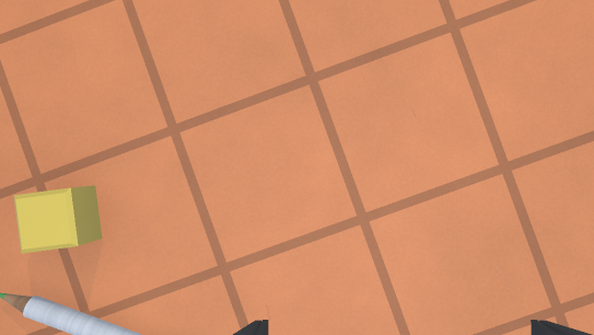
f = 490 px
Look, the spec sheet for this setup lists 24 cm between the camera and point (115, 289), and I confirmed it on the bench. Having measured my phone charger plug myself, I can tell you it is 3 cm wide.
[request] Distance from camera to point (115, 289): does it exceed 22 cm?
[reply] yep
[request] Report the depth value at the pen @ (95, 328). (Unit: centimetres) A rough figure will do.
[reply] 23
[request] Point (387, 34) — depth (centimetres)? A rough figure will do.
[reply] 23
